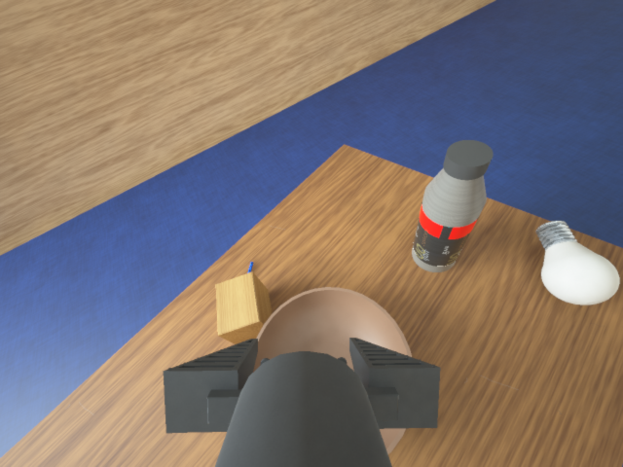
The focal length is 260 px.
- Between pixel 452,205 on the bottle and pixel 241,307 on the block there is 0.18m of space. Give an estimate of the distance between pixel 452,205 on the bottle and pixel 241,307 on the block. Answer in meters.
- 0.18m
